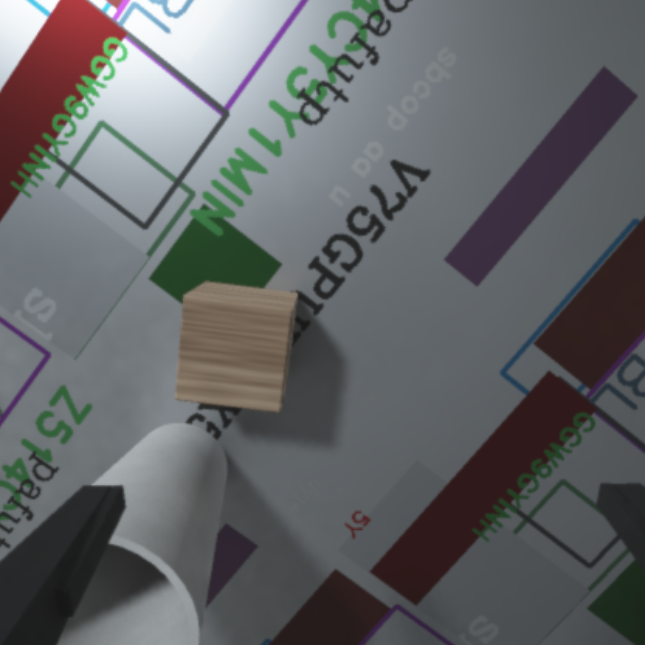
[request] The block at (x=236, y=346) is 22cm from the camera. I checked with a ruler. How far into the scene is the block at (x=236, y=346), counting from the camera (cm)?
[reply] That's given as 22 cm.
